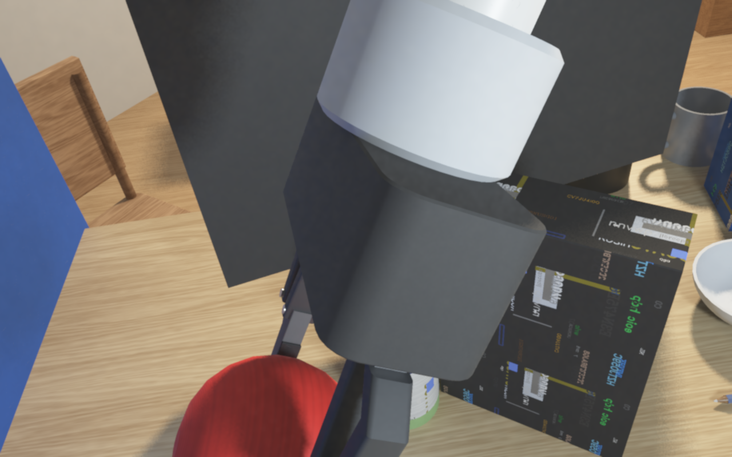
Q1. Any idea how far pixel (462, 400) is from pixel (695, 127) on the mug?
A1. ~468 mm

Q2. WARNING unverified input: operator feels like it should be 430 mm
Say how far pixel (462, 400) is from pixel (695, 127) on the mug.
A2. ~468 mm

